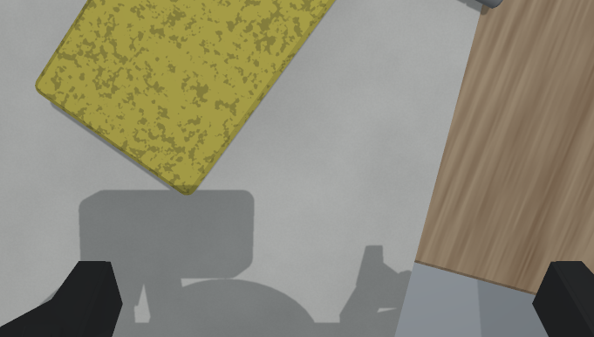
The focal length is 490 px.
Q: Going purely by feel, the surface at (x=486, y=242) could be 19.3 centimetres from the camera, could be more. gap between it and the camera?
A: 22.8 centimetres
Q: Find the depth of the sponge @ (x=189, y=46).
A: 18 centimetres
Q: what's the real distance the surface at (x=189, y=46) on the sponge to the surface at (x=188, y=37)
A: 0.3 centimetres
